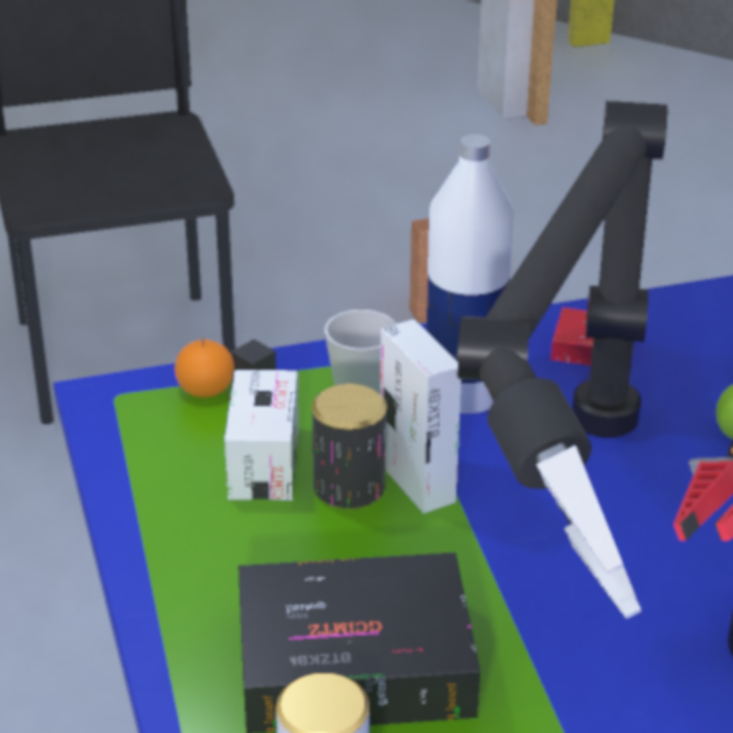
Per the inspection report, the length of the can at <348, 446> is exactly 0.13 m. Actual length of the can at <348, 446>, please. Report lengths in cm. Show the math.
True size ≈ 13.0 cm (given)
So the length is 13.0 cm.
